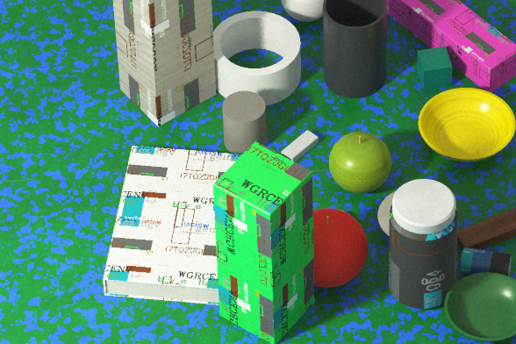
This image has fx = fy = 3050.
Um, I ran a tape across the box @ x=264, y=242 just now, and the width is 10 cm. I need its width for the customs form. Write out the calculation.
True size = 10.0 cm (given)
There's nothing to calculate: the width is 10.0 cm.
